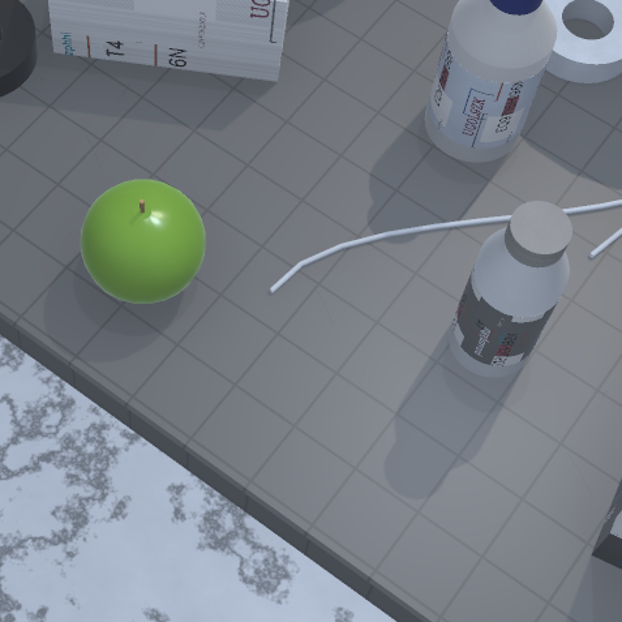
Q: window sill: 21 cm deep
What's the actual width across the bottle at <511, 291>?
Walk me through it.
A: Depth ≈ 71.6 cm
Endpoints: (473, 268), (553, 308)
Size in pixels = √((553 − 473)² + (308 − 268)²) = 89 px
Focal length ≈ 1420 px
Physical size = depth × size in pixels ÷ focal length = 71.6 × 89 ÷ 1420 = 4.5 cm
